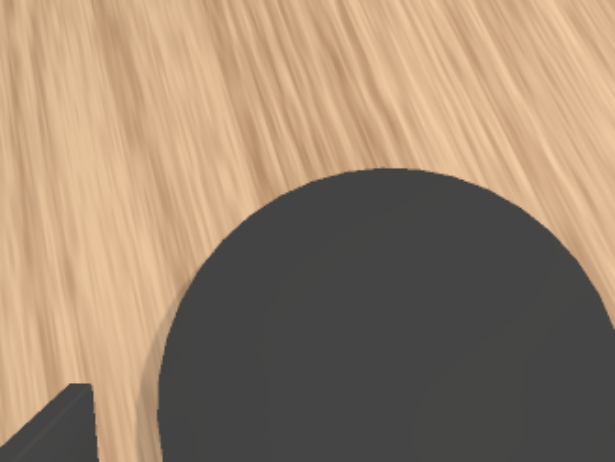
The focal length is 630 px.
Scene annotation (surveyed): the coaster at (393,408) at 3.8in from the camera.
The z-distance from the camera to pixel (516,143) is 4.5in.
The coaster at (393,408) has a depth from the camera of 3.8in.
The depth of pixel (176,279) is 4.5in.
